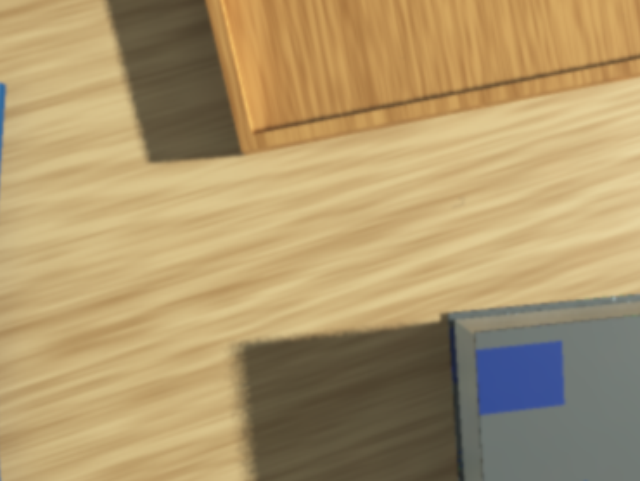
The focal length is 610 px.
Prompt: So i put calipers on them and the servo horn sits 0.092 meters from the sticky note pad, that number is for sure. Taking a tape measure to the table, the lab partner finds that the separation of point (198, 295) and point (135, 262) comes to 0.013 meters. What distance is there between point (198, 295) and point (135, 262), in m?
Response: 0.013 meters.

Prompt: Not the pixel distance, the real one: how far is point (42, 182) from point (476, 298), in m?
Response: 0.086 meters.

